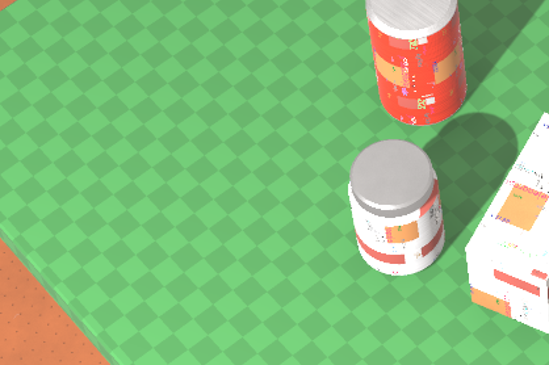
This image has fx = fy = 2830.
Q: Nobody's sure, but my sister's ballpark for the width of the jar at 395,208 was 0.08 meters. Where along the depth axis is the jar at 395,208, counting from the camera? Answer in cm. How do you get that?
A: Real size ≈ 6.1 cm
Edge pixels: (353, 213), (438, 201)
Apparent size = √((438 - 353)² + (213 - 201)²) = 86 px
Distance from the camera = focal length × real size / apparent size = 2830 × 6.1 / 86 = 200.7 cm
